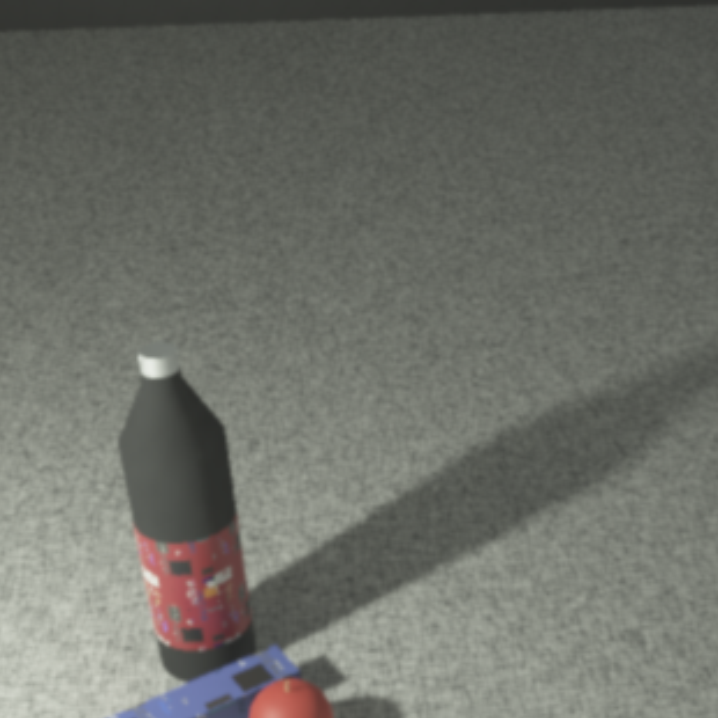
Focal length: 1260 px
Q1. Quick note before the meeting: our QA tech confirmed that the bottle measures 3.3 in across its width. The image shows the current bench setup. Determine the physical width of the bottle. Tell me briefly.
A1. According to the information above, 3.3 in.

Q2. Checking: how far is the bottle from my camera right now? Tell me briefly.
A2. 40.1 in from the camera.

